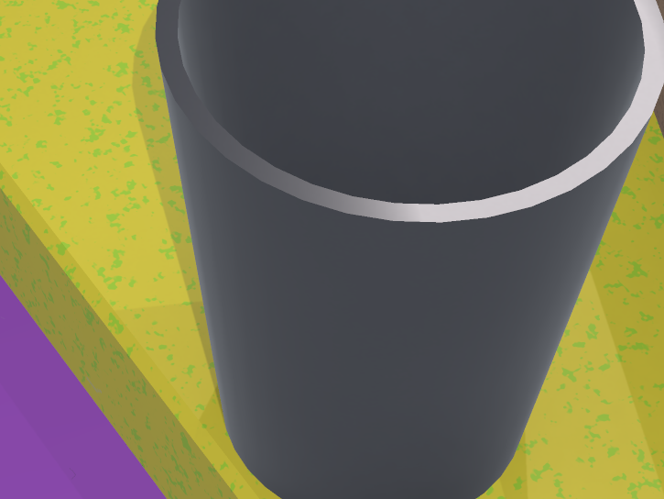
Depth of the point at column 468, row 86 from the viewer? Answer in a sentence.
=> The range from the camera to the point at column 468, row 86 is 385 mm.
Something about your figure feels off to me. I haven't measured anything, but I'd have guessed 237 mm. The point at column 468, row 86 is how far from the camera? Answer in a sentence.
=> The depth of the point at column 468, row 86 is 385 mm.
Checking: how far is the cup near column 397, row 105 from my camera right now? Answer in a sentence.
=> In camera coordinates, the cup near column 397, row 105 has a depth of 391 mm.
